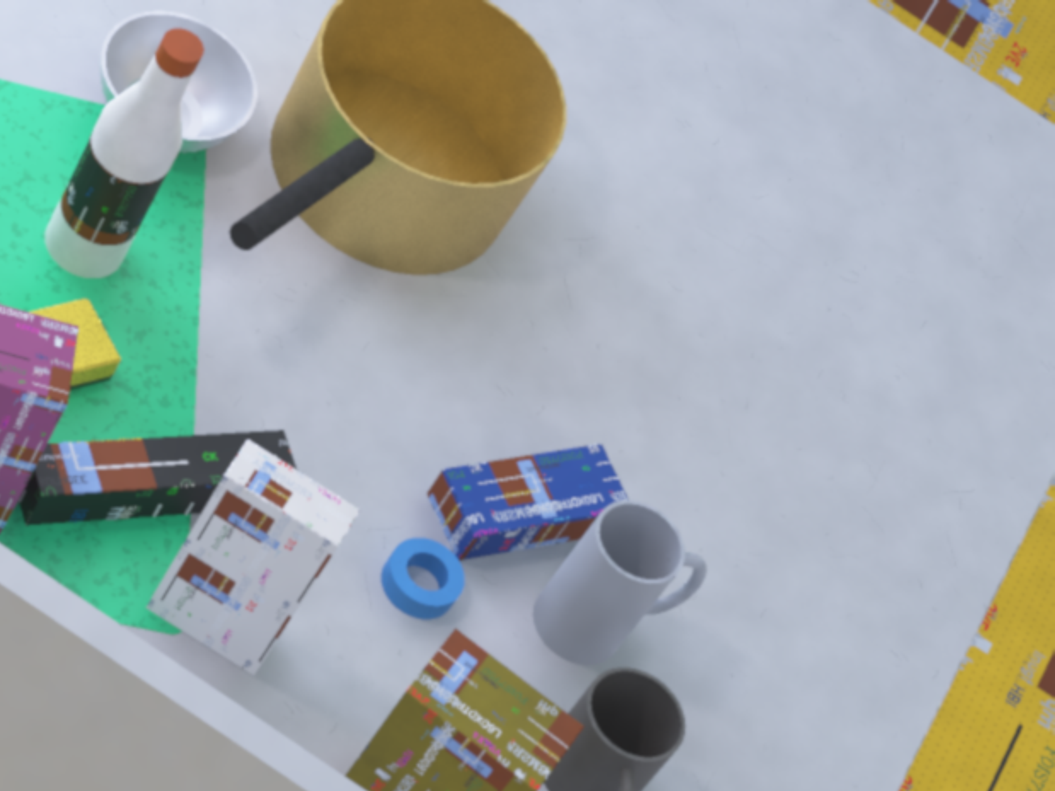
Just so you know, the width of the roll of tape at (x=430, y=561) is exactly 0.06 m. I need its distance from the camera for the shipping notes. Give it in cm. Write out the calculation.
Physical span ~ 6.0 cm, as given
Edge pixels: (390, 555), (454, 601)
Span in pixels = sqrt((454 - 390)**2 + (601 - 555)**2) = 79 px
Focal length ~ 3670 px
Depth = focal length * physical span / span in pixels = 3670 * 6.0 / 79 = 278.7 cm
